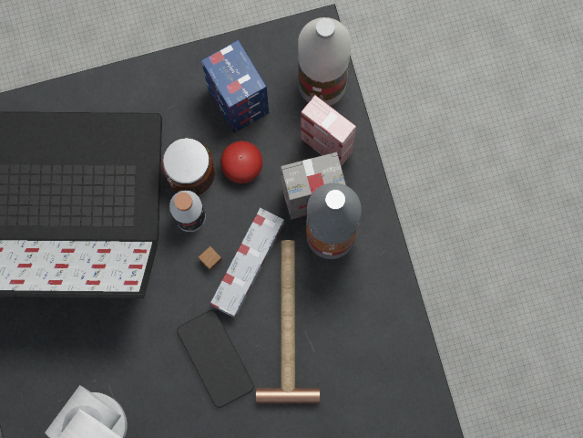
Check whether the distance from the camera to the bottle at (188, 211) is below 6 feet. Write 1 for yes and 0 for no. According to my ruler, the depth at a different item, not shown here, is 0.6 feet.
0
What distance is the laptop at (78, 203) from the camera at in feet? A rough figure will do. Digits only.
8
